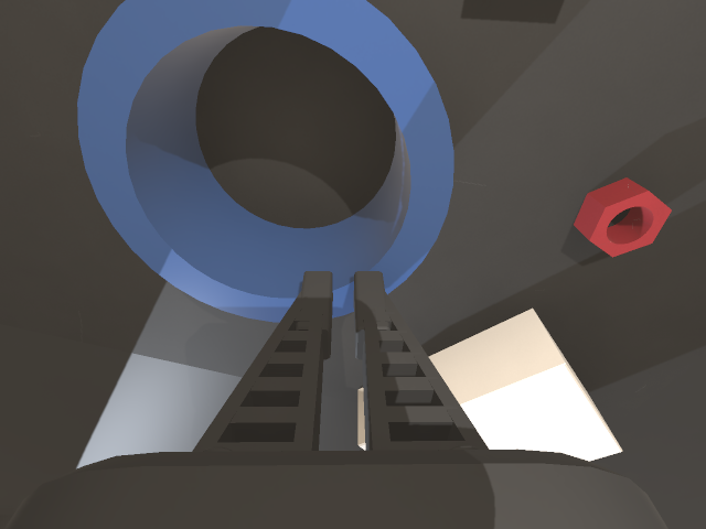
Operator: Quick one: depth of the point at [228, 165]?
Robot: about 5.7 in
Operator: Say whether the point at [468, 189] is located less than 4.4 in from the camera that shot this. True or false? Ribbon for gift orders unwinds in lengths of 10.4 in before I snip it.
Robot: false
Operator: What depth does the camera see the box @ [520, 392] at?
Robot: about 6.5 in
